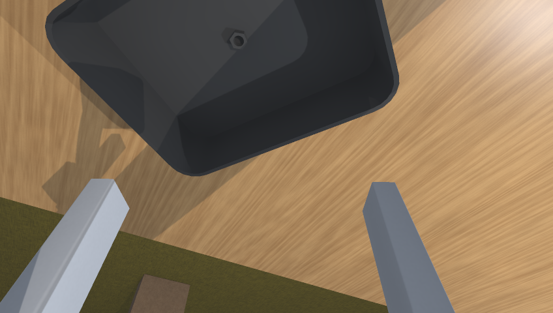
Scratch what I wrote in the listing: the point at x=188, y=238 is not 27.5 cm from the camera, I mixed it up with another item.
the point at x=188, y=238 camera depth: 33.9 cm
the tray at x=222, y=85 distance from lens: 20.3 cm
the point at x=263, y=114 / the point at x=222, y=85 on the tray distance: 3.8 cm
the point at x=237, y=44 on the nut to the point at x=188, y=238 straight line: 24.2 cm
